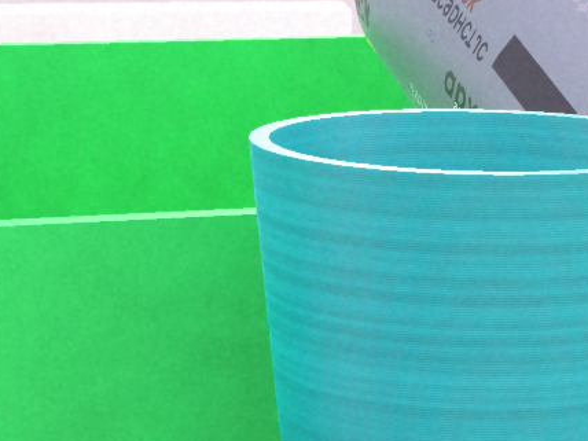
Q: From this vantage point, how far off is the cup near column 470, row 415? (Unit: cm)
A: roughly 41 centimeters
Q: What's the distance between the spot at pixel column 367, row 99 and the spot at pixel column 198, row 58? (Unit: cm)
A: roughly 5 centimeters
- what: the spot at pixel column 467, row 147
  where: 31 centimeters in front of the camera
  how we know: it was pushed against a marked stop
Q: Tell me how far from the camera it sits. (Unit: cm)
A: 31 centimeters
